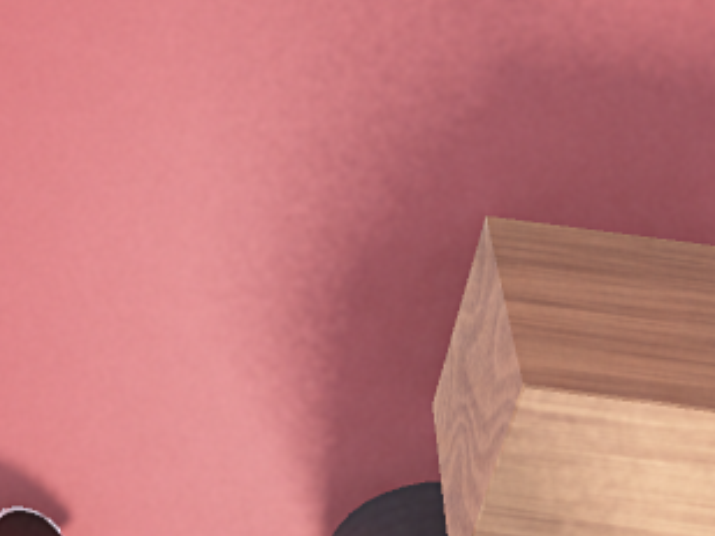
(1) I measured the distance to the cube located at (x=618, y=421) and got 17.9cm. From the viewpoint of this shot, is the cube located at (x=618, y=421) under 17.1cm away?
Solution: No
